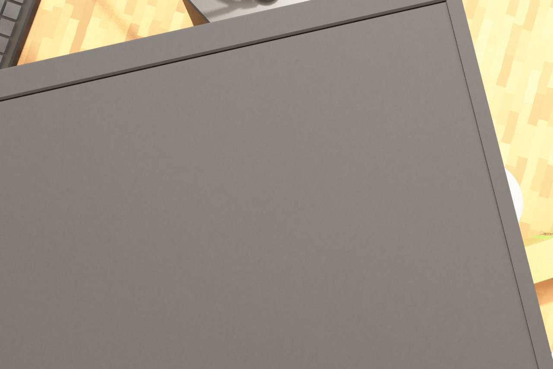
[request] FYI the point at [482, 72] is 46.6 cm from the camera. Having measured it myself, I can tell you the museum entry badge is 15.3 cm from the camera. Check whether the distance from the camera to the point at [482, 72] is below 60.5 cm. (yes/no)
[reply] yes
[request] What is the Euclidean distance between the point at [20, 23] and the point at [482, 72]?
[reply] 39.4 cm
